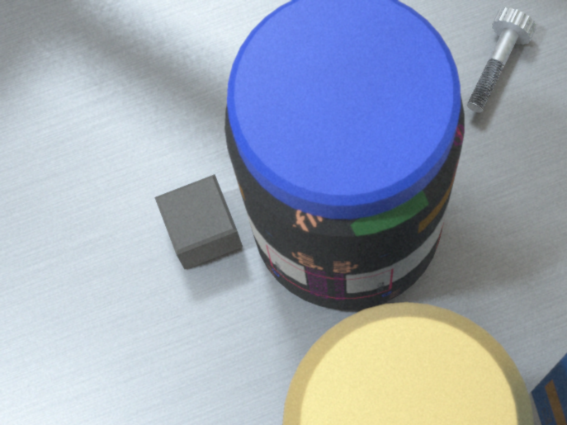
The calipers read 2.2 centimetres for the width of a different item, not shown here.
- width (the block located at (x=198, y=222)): 2 centimetres
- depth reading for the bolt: 40.7 centimetres
